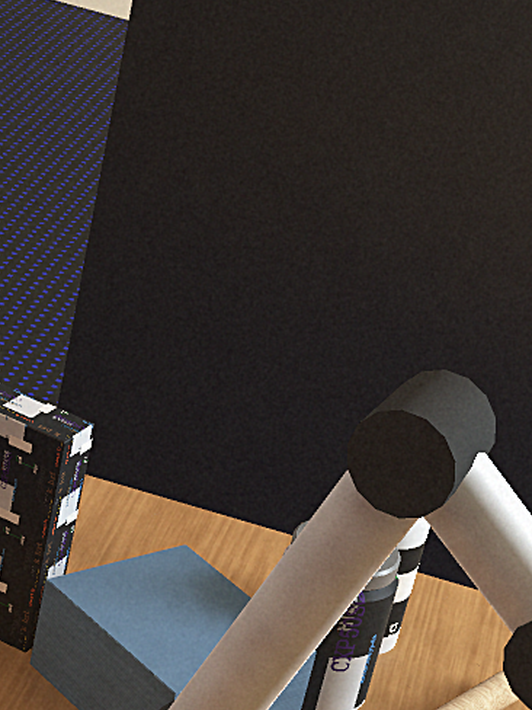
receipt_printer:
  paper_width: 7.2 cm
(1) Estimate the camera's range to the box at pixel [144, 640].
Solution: 136.6 cm
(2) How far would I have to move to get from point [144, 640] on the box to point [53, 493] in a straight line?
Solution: 11.8 cm
